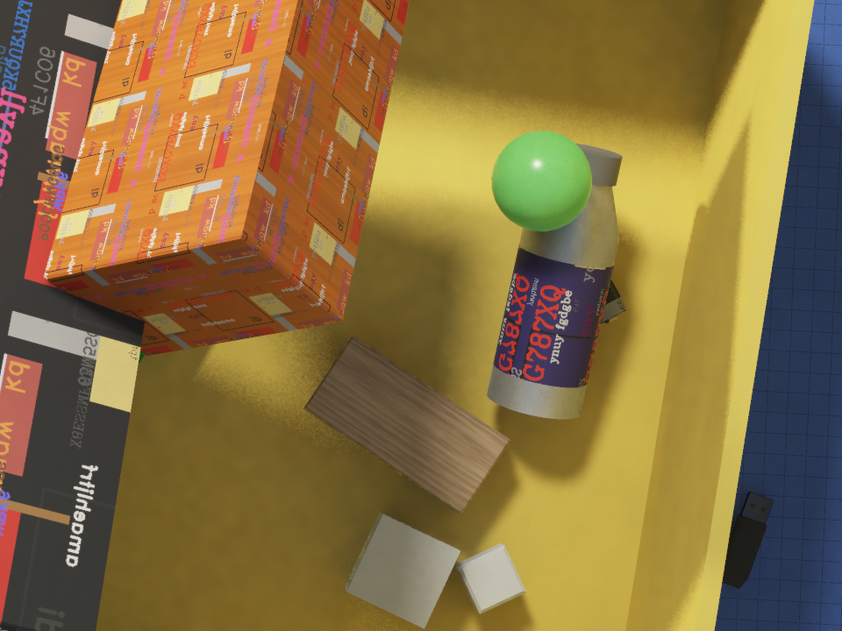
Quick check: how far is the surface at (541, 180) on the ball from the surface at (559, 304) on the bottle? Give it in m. ~0.068 m
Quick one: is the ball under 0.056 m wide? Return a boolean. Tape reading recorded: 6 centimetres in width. false
